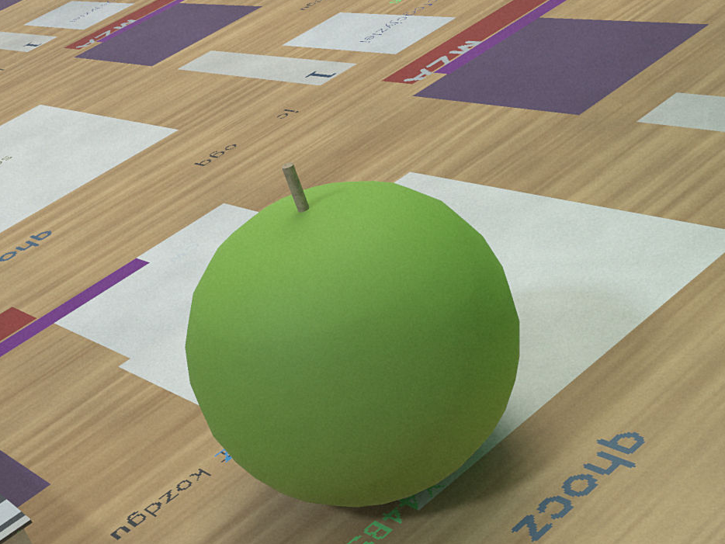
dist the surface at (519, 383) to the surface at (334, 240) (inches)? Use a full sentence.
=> The segment joining the surface at (519, 383) and the surface at (334, 240) has a length of 3 inches.
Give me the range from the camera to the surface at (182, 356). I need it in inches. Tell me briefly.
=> The surface at (182, 356) sits 14.7 inches from the camera.
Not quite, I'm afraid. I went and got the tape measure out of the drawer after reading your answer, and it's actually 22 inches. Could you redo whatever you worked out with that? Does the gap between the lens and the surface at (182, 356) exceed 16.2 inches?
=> yes
